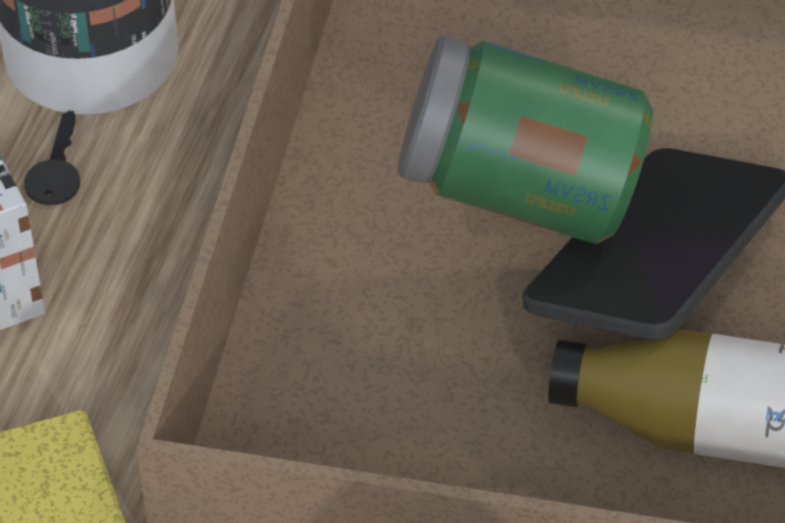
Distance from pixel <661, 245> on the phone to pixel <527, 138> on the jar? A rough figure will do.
0.1 m
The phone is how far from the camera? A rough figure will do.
1.6 m
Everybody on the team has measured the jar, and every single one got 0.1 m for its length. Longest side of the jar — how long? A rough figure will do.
0.1 m
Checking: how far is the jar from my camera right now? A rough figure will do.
1.4 m
